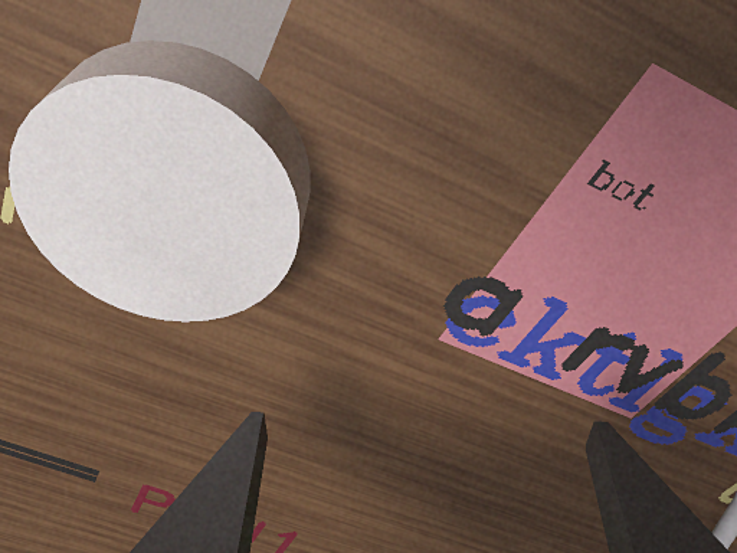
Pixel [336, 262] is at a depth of 6 inches.
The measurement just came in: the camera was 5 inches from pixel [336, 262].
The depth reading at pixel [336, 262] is 5 inches.
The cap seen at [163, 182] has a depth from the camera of 4 inches.
